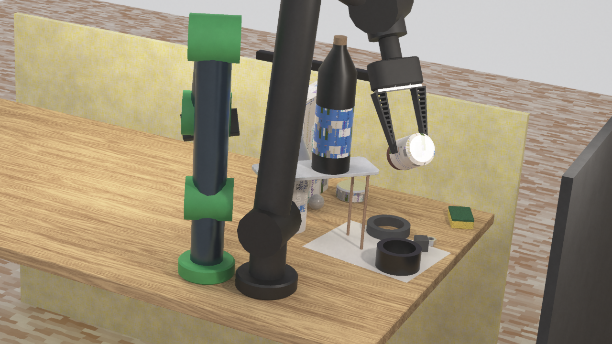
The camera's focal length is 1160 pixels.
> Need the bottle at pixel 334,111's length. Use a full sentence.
Along its longest axis, the bottle at pixel 334,111 measures 32 cm.
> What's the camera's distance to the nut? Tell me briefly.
The depth of the nut is 279 cm.
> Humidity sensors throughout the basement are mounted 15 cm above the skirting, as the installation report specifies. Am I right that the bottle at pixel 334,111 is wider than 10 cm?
No.
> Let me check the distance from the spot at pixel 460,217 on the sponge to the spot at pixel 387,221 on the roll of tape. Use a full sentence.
As the crow flies, the spot at pixel 460,217 on the sponge to the spot at pixel 387,221 on the roll of tape is 18 cm.
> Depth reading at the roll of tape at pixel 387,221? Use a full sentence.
The roll of tape at pixel 387,221 has a depth from the camera of 289 cm.
